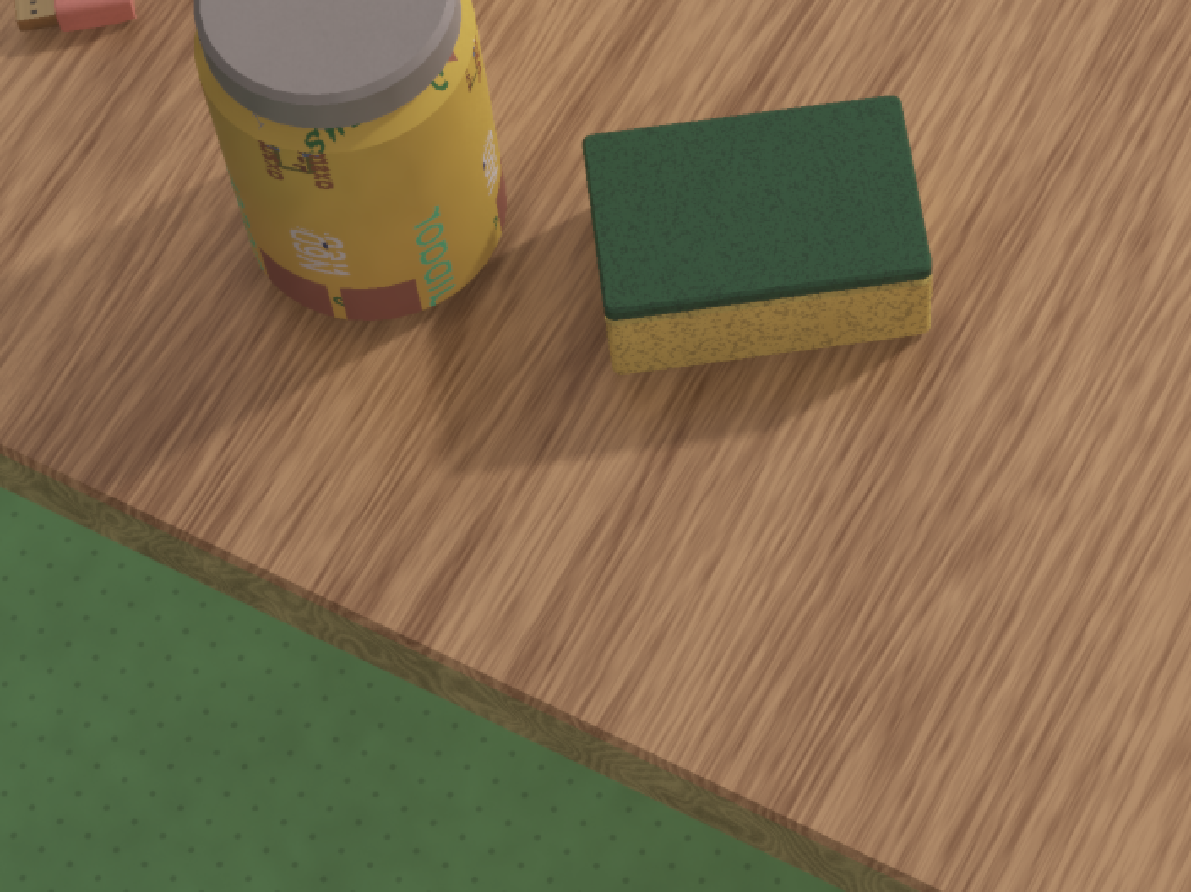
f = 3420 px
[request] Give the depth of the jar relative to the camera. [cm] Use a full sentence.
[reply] The distance from the camera to the jar is 87.9 cm.
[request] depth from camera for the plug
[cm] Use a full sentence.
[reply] In camera coordinates, the plug has a depth of 101.6 cm.
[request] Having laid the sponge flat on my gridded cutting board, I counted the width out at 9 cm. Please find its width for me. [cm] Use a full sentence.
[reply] In reality, the sponge is 9 cm wide.
